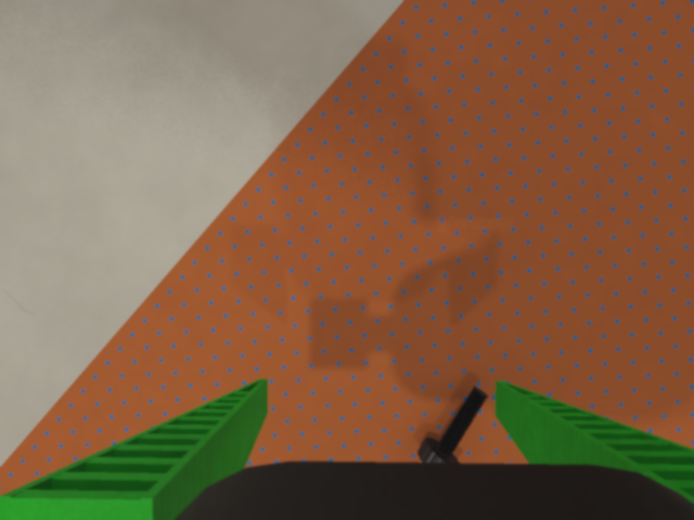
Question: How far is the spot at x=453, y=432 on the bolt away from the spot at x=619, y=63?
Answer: Approx. 19.8cm.

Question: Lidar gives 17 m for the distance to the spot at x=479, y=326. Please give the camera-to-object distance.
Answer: 17 m can't be right. It looks like about 16.7cm.

